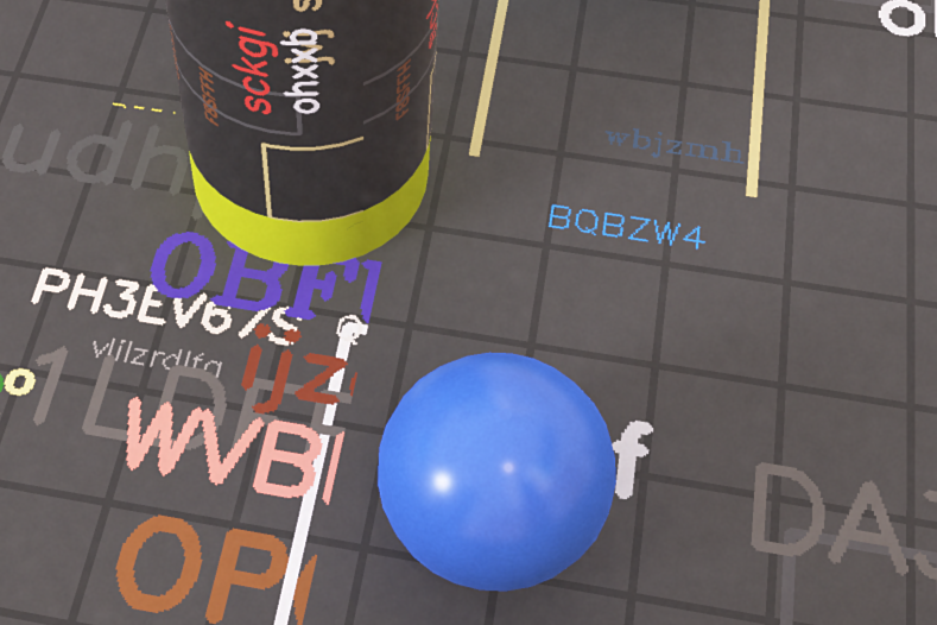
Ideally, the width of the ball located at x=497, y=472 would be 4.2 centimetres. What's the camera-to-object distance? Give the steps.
True span ≈ 3.8 cm
Edges: (379, 472), (614, 472)
Span in pixels = 614 − 379 = 235 px
Focal length ≈ 1520 px
Depth = focal length × true span / span in pixels = 1520 × 3.8 / 235 = 24.6 cm
